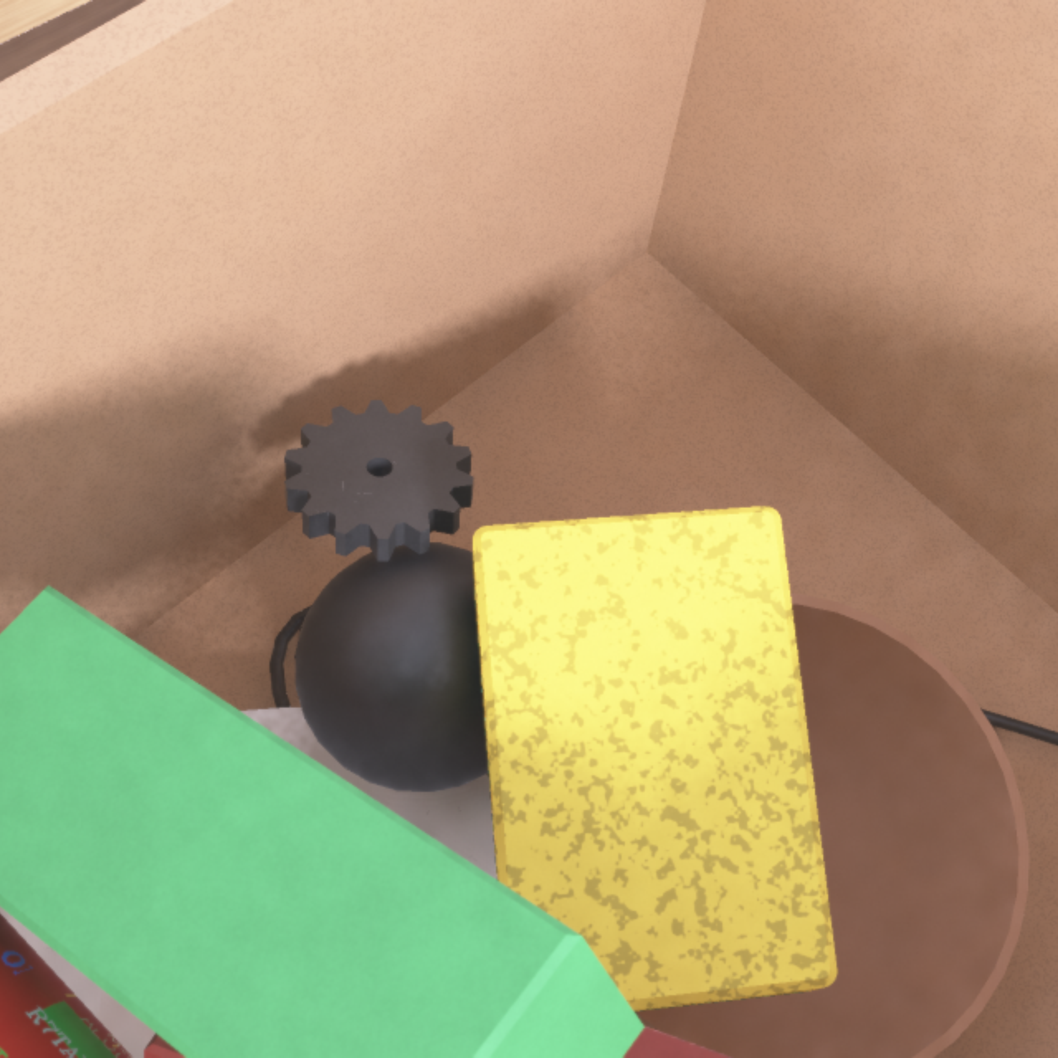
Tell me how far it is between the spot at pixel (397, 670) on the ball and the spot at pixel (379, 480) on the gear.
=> About 5.1 cm
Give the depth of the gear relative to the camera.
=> About 46 cm
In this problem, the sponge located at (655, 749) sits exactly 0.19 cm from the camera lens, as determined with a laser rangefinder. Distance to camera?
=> About 41.8 cm, going by the photo. Is 0.19 cm a typo?
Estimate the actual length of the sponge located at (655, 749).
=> About 11.2 cm
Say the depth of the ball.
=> About 43.9 cm
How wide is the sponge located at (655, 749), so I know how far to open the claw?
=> About 7.2 cm
